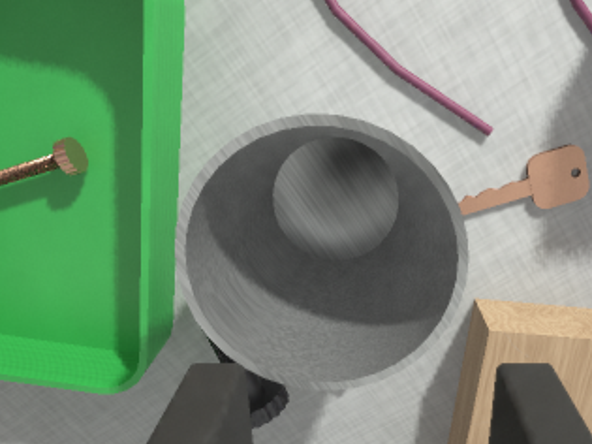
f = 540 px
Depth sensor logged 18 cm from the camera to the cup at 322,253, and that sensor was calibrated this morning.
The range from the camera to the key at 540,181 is 16.5 cm.
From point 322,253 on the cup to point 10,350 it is 11.3 cm.
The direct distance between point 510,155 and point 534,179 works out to 1.1 cm.
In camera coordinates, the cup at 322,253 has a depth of 18 cm.
